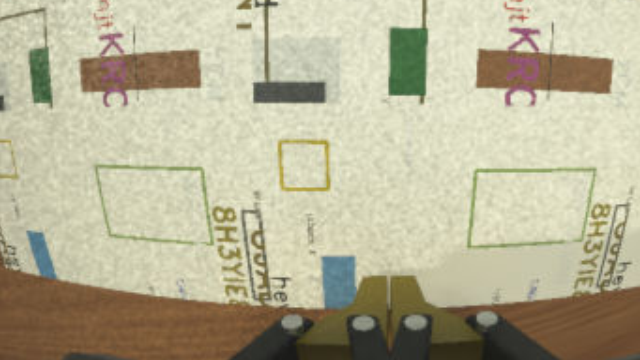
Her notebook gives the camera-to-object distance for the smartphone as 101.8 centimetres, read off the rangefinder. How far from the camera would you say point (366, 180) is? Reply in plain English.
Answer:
About 10.1 centimetres.
